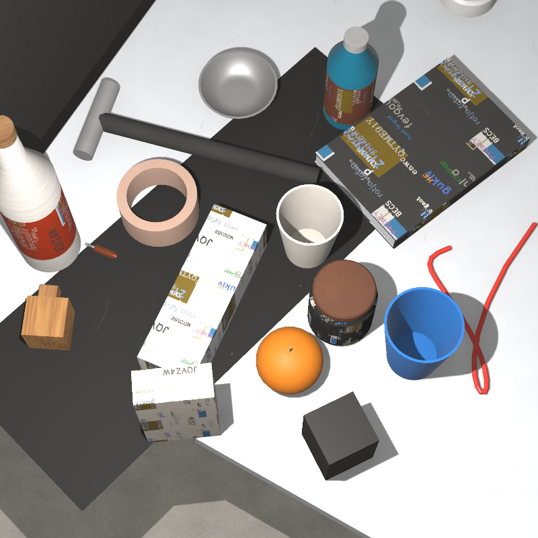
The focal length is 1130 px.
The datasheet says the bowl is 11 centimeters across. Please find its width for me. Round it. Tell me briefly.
11 centimeters
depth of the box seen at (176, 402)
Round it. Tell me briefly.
That's 125 centimeters.
